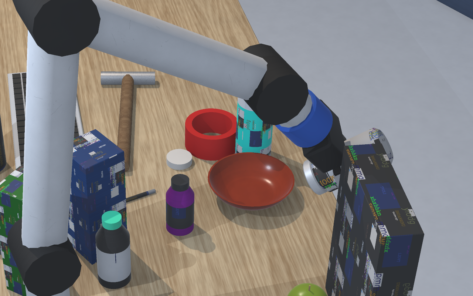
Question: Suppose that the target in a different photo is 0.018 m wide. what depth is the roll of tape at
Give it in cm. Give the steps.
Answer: Physical span ~ 9.3 cm
Edges: (185, 134), (235, 134)
Span in pixels = 235 - 185 = 50 px
Focal length ~ 960 px
Depth = focal length * physical span / span in pixels = 960 * 9.3 / 50 = 178.6 cm
